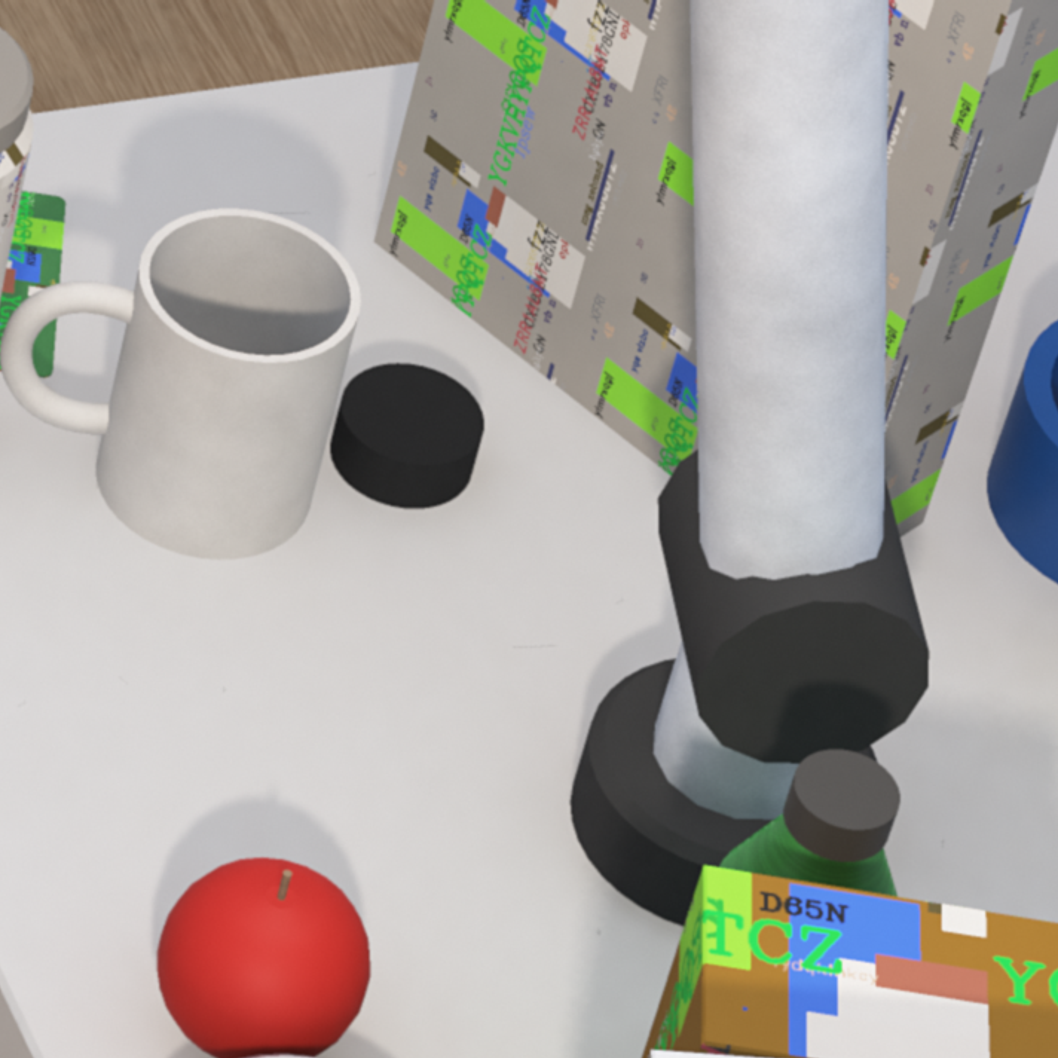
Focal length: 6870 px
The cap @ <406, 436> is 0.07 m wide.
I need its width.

0.07 m

